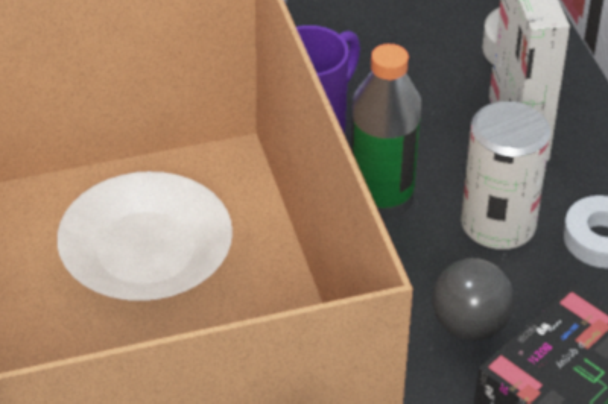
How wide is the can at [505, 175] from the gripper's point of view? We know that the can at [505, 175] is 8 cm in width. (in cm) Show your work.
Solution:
Real span ≈ 8.0 cm (given)
So the width is 8.0 cm.
